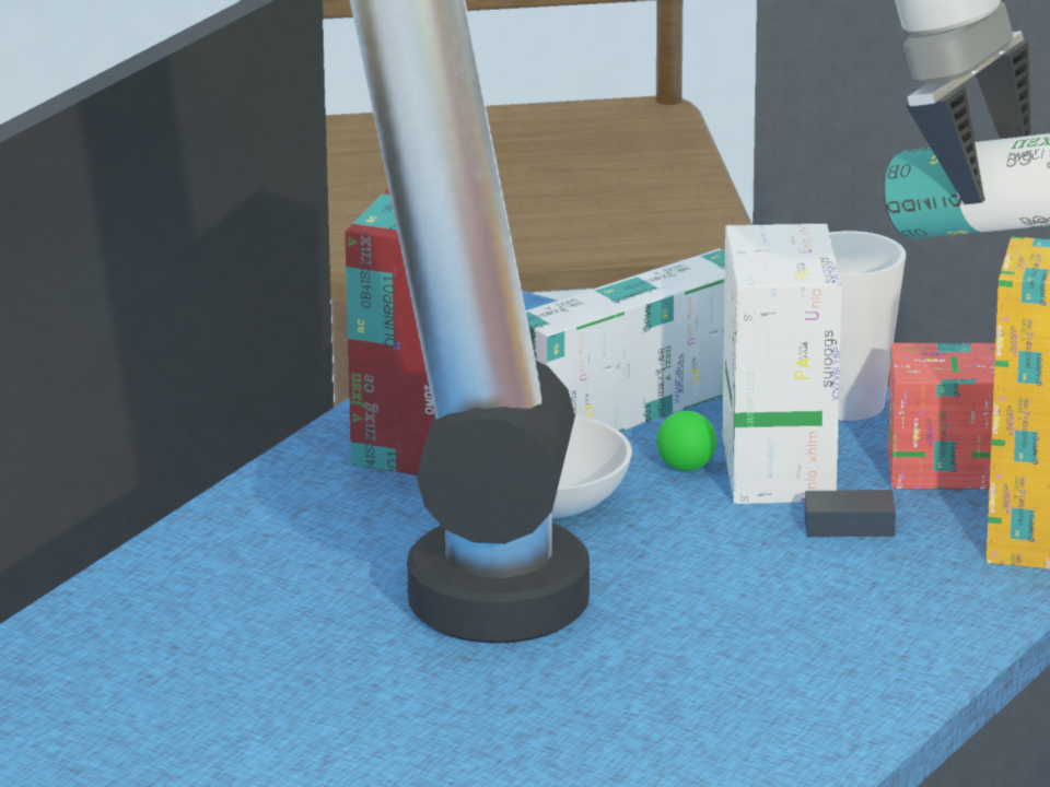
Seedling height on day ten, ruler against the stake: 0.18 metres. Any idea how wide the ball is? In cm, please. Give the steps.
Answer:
Distance from the camera ≈ 294.2 cm
Endpoints: (656, 441), (715, 441)
Apparent span = 715 - 656 = 59 px
Focal length ≈ 4470 px
True span = distance from the camera * apparent span / focal length = 294.2 * 59 / 4470 = 3.9 cm
